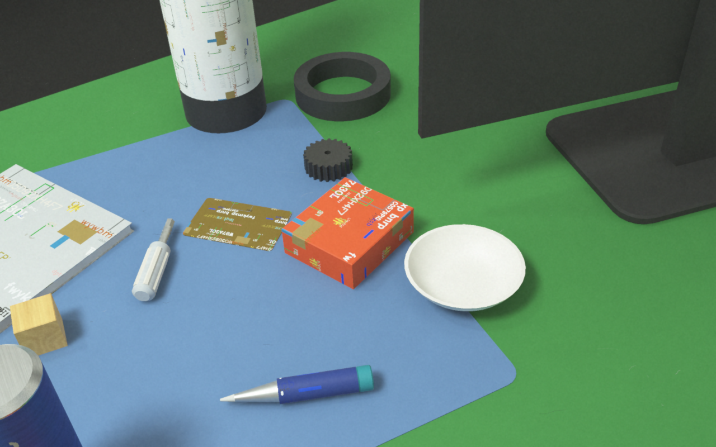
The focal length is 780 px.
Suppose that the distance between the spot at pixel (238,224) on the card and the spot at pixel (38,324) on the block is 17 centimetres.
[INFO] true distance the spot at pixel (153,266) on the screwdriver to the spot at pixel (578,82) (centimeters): 34
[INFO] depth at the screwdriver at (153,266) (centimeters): 56.5
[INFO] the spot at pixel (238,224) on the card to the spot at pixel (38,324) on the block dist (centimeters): 17
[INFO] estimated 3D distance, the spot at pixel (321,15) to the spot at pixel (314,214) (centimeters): 37.9
